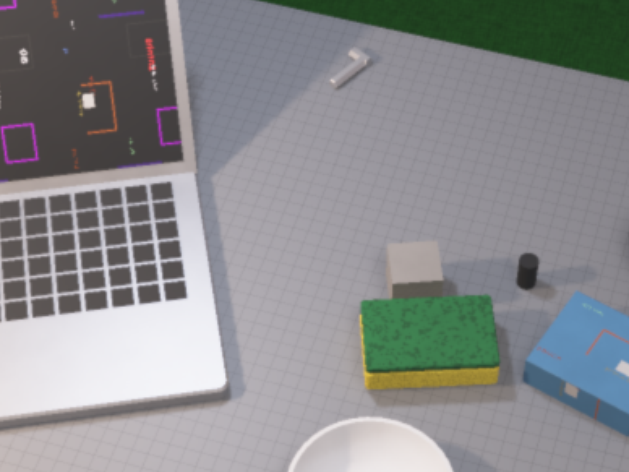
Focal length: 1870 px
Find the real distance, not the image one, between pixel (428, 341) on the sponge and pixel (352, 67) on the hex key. 0.29 meters
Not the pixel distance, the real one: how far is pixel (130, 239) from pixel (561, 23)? 1.24 meters
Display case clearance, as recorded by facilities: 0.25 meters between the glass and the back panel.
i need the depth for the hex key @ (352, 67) 1.49 meters
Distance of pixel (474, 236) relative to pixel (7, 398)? 0.36 meters
